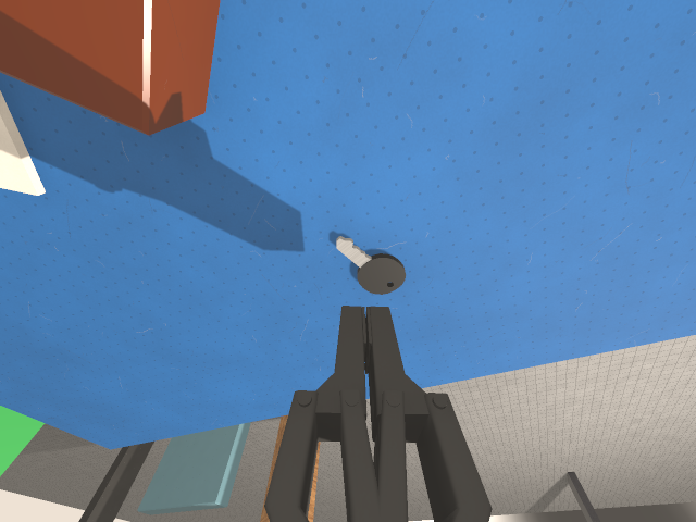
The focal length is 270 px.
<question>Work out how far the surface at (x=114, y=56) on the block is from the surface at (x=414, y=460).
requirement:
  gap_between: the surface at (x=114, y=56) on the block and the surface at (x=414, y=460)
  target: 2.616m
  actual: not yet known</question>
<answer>2.591m</answer>
